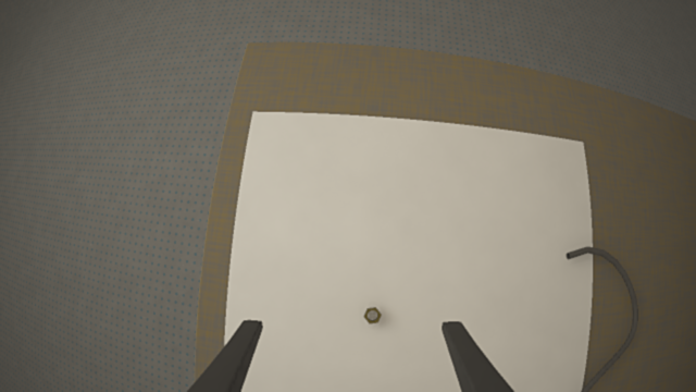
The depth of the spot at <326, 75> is 32 centimeters.
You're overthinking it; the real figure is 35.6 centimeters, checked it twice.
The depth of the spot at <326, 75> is 35.6 centimeters.
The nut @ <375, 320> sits 28.9 centimeters from the camera.
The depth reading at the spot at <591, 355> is 27.7 centimeters.
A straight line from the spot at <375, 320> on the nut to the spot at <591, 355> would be 25.8 centimeters long.
